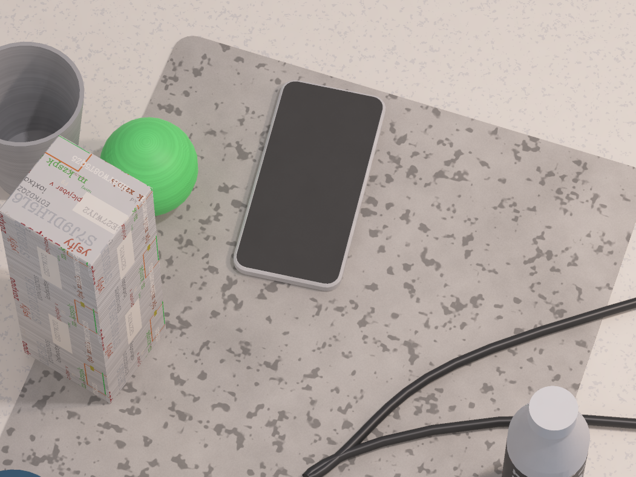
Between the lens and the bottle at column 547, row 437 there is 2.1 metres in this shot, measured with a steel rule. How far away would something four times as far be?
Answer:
8.4 metres.
